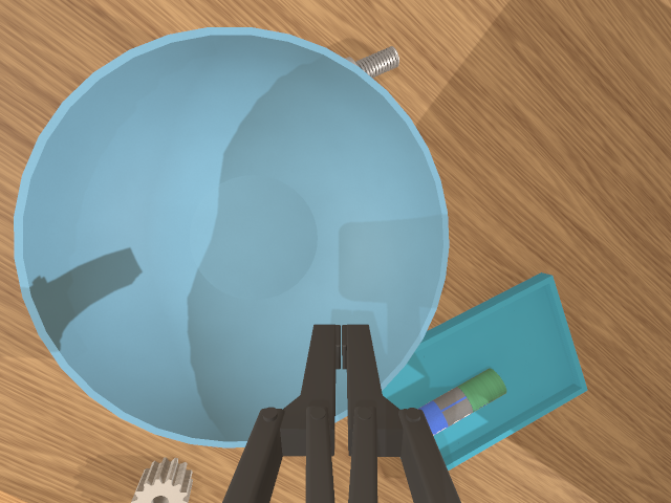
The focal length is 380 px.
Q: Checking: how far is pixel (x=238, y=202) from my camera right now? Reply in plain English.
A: Estimated at 216 mm.
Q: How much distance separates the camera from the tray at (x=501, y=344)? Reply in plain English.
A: Its depth is about 266 mm.
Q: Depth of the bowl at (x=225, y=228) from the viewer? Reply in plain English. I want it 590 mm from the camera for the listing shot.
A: I'd estimate 217 mm.
